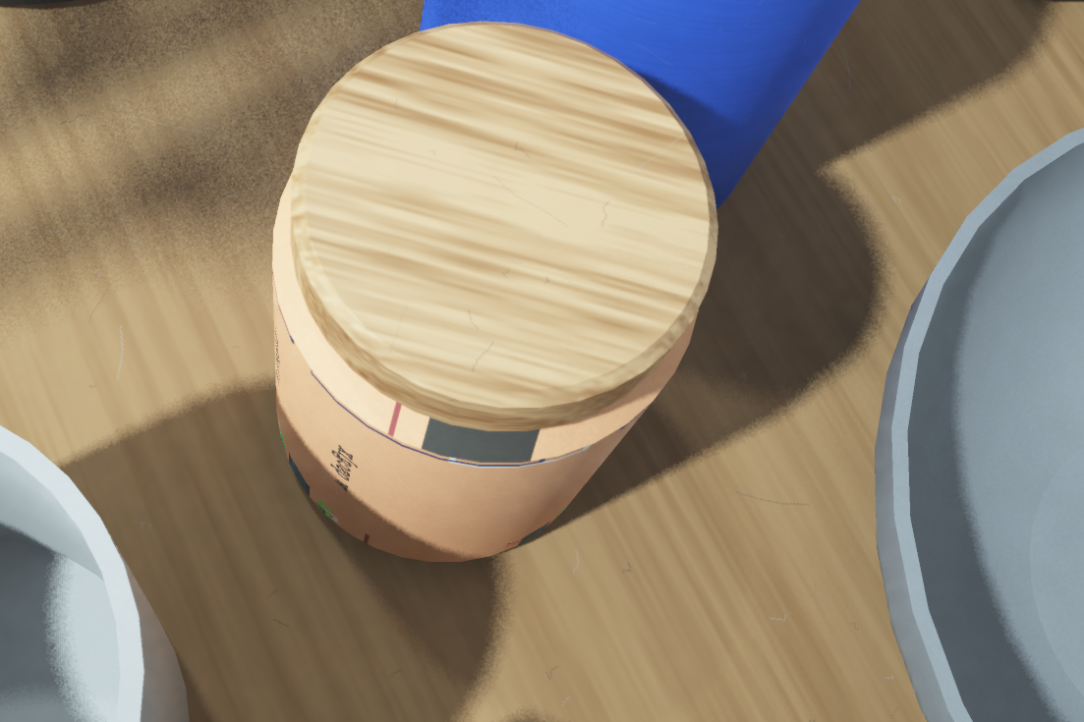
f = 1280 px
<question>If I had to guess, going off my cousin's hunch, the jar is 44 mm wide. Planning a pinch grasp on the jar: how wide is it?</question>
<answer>67 mm</answer>
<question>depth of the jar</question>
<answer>182 mm</answer>
